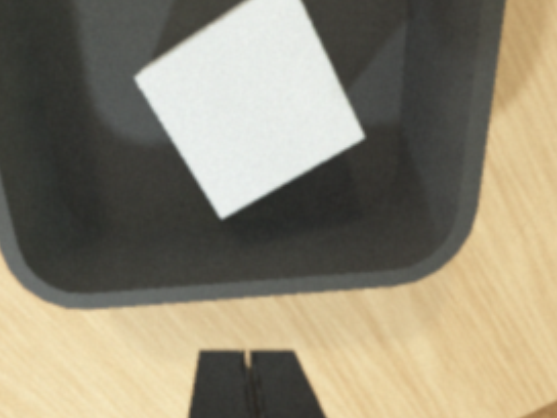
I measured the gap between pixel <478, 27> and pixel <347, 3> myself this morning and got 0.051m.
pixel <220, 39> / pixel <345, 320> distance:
0.12m
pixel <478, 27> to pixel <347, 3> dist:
0.051m
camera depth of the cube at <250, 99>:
0.137m
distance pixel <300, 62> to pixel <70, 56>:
0.076m
